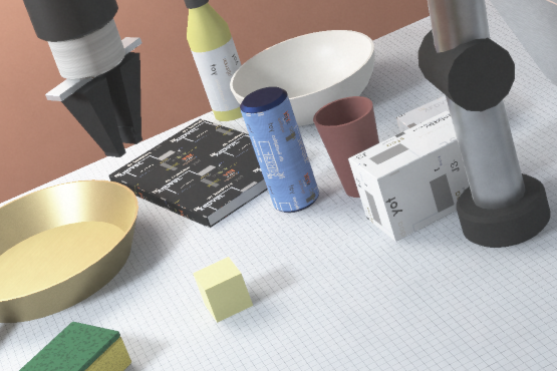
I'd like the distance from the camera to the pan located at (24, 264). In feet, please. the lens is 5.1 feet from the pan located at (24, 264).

The camera is 5.1 feet from the pan located at (24, 264).

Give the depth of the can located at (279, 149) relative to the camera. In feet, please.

4.7 feet.

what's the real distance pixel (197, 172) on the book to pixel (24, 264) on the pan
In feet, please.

It comes to 0.7 feet.

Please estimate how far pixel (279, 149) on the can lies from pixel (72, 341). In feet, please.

It comes to 1 foot.

